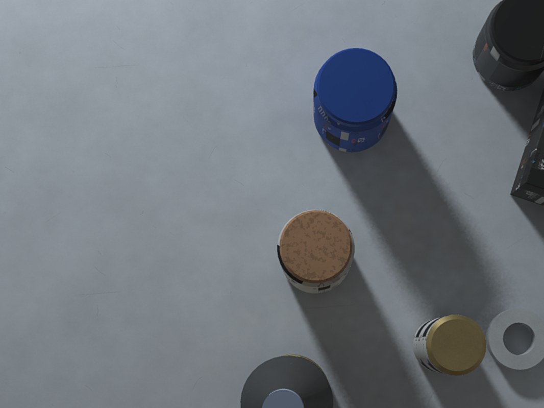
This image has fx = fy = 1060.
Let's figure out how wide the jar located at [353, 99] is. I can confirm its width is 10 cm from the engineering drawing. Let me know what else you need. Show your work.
Real size ~ 10.0 cm (your figure)
So the width is 10.0 cm.
